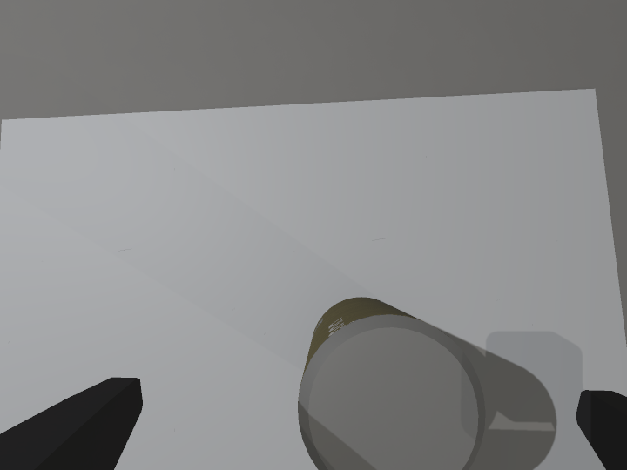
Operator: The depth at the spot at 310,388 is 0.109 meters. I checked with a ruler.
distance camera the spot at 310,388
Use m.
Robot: Relative to the camera, the spot at 310,388 sits at a depth of 0.109 meters.
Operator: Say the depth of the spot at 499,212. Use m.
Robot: The camera depth at the spot at 499,212 is 0.211 meters.
